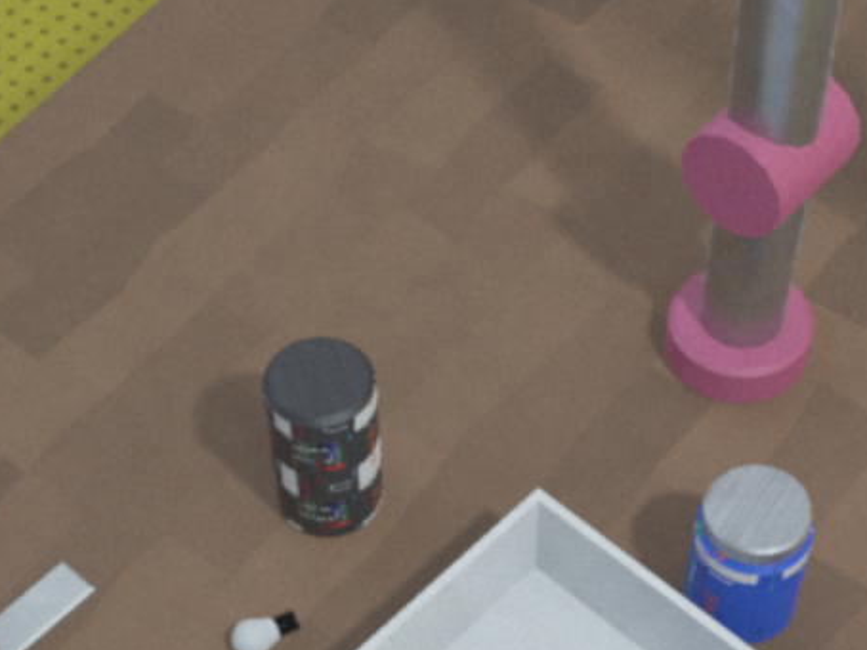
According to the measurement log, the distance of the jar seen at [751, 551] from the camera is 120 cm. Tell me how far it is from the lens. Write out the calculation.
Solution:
Depth ≈ 120.0 cm (given)
So the depth is 120.0 cm.
